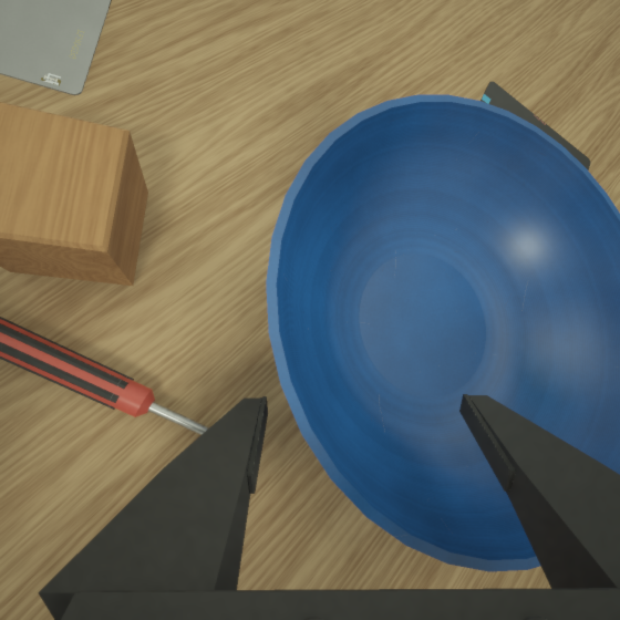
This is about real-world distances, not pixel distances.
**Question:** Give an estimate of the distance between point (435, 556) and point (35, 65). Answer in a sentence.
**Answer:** Going straight from point (435, 556) to point (35, 65) covers 8.9 inches.

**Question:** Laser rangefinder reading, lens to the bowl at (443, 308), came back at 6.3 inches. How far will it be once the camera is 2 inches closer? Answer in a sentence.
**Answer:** Going by the figure you gave, it's 4.3 inches.

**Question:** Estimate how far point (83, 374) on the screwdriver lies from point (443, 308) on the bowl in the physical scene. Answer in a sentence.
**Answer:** Measured in 3D, the distance from point (443, 308) on the bowl to point (83, 374) on the screwdriver is 5.6 inches.

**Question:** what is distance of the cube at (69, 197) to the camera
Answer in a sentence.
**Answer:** In camera coordinates, the cube at (69, 197) has a depth of 3.6 inches.

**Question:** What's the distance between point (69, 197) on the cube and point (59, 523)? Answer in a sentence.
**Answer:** Taking depth into account, point (69, 197) on the cube and point (59, 523) are 3.9 inches apart.

